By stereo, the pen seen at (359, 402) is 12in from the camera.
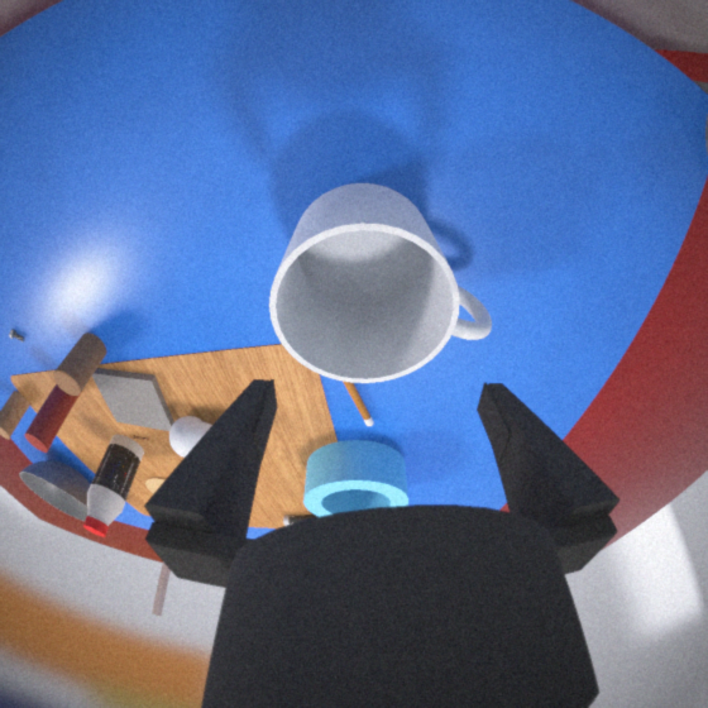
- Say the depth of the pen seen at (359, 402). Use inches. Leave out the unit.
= 12
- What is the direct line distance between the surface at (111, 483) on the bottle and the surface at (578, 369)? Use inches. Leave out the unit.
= 20.7
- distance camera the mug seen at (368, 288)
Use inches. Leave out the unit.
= 9.2
